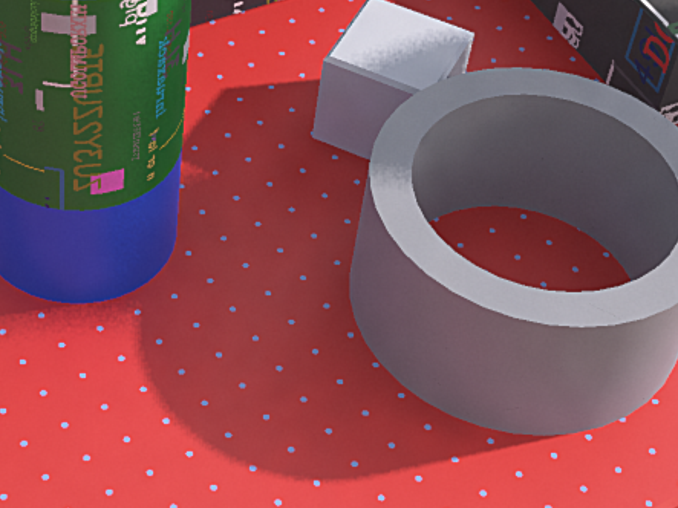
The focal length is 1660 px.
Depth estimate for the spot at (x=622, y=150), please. Around 19.5 inches.
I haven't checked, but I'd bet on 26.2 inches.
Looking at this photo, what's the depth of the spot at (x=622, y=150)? Estimated at 19.5 inches.
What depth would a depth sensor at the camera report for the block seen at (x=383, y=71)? 20.1 inches.
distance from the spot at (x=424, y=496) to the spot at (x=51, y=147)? About 5.4 inches, straight-line.
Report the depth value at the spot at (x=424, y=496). It's roughly 17.8 inches from the lens.
